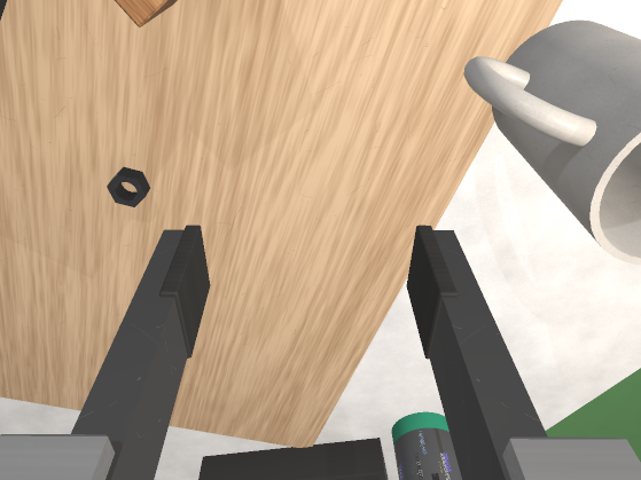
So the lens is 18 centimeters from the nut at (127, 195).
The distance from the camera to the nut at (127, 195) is 18 centimeters.
